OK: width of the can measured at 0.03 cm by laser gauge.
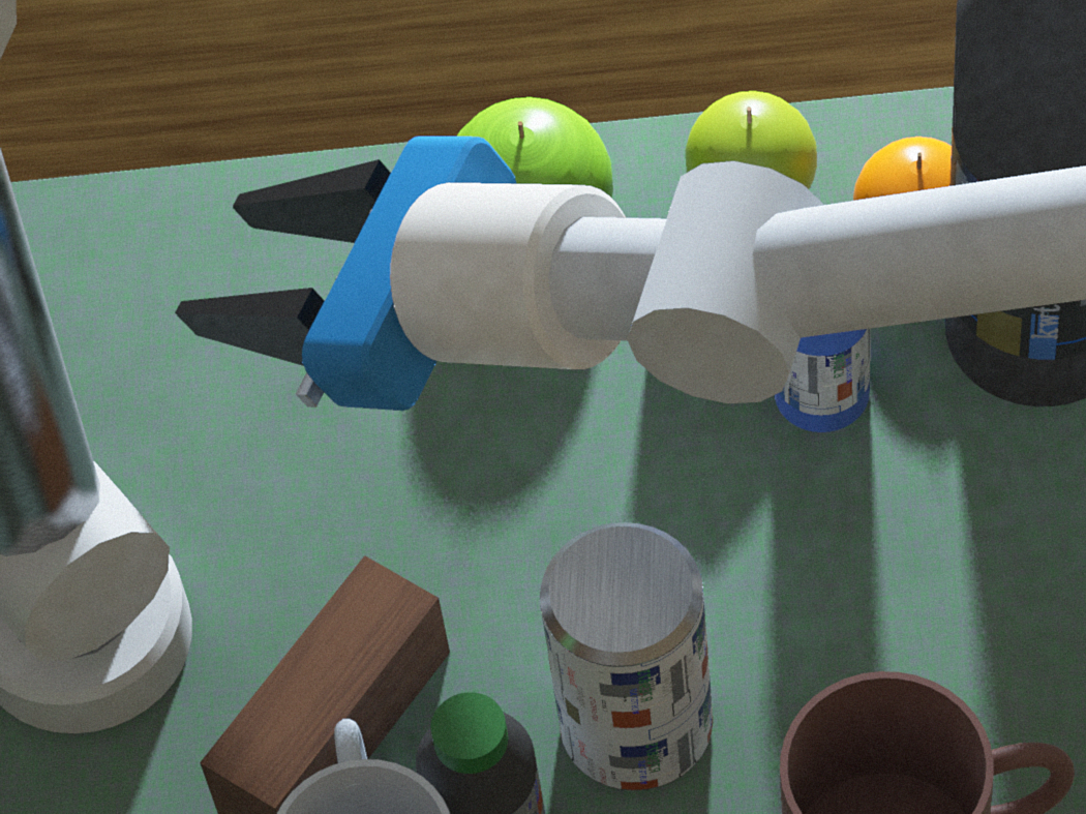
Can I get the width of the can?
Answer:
Roughly 6 cm. The 0.03 cm figure must have the wrong number or unit.
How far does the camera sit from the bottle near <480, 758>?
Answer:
Around 142 cm.
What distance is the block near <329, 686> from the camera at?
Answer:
Around 150 cm.
